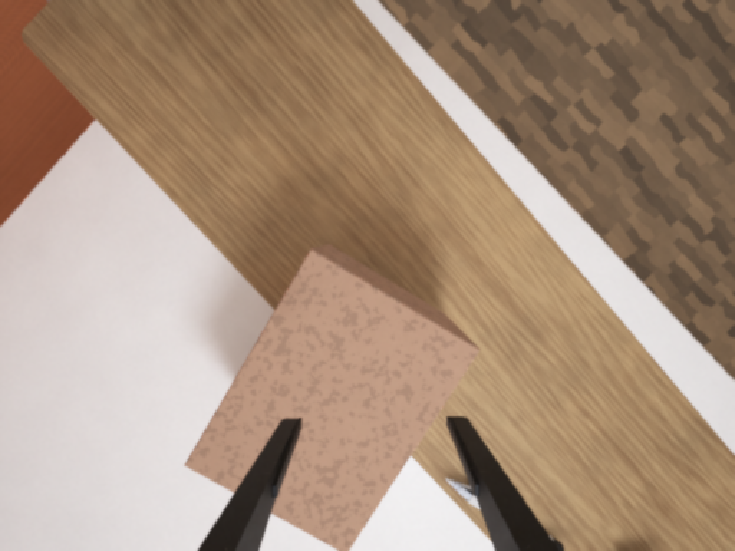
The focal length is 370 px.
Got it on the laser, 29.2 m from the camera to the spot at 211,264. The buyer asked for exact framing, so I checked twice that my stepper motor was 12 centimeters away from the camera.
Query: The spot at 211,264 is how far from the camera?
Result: I think there's been a mix-up: it looks like 29.2 centimeters, not 29.2 m.
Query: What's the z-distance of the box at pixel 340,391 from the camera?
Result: roughly 20.2 centimeters
